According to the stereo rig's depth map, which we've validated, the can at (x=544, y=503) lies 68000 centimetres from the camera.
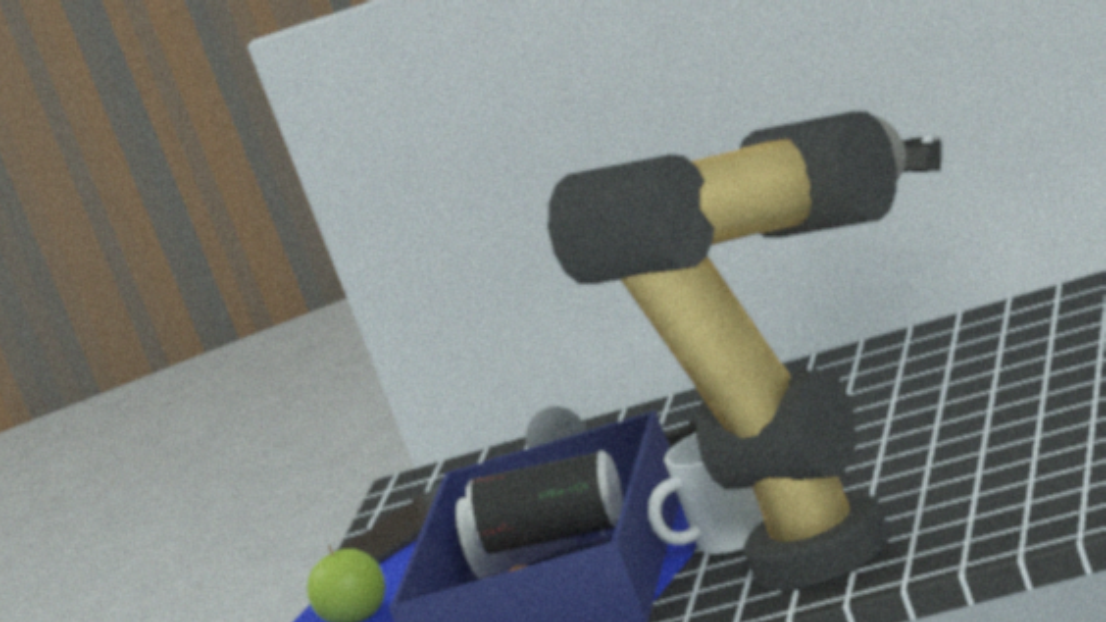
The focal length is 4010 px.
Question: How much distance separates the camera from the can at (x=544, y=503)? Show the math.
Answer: 68000 centimetres can't be right, so I'll go by the picture.
Real size ≈ 13.1 cm
Edges: (469, 519), (620, 487)
Size in the image = √((620 - 469)² + (519 - 487)²) = 154 px
Depth = focal length · real size / size in the image = 4010 · 13.1 / 154 = 341.1 cm
